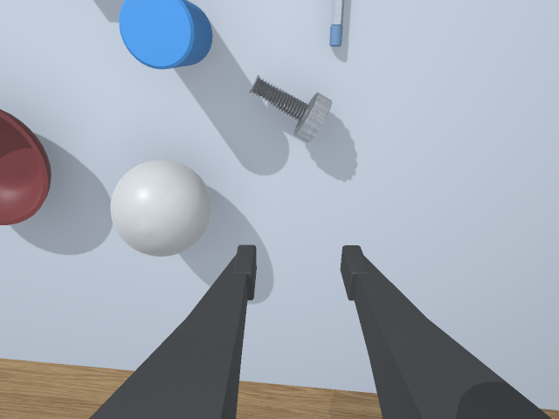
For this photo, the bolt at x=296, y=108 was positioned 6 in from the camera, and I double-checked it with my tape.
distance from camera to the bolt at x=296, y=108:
6 in
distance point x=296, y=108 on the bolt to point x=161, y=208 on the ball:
2.8 in
